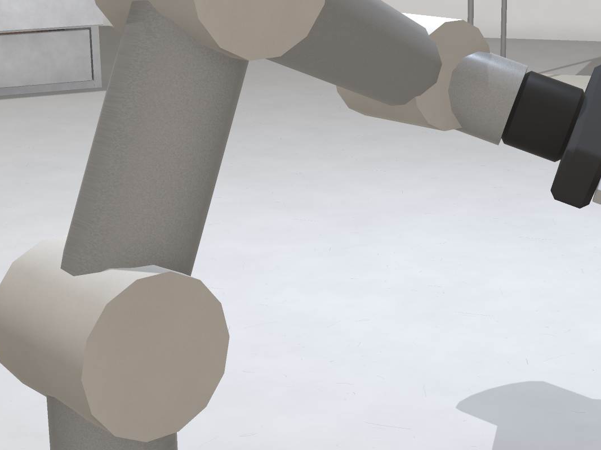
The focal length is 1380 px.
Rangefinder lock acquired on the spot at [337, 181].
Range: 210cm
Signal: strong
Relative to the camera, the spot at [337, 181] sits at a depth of 210cm.
